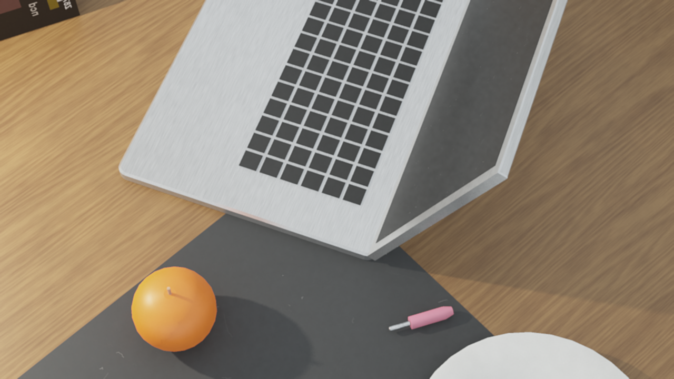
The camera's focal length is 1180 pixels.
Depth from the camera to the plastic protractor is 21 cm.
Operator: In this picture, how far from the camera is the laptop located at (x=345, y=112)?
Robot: approximately 103.8 cm
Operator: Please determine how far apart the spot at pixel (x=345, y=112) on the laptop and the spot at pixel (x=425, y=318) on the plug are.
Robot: approximately 20.4 cm
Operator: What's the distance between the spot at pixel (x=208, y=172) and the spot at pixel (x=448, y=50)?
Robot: approximately 24.7 cm
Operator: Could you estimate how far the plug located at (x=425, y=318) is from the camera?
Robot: approximately 94.9 cm
